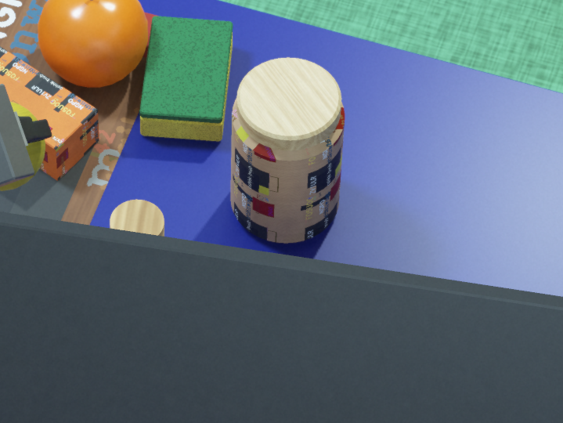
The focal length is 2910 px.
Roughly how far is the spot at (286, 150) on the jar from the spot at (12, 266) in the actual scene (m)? 0.46 metres
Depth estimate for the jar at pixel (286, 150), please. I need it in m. 1.88 metres
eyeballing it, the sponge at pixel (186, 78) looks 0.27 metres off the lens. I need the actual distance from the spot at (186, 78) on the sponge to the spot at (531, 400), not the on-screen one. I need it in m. 0.6 metres
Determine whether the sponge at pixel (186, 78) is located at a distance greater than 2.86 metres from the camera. no
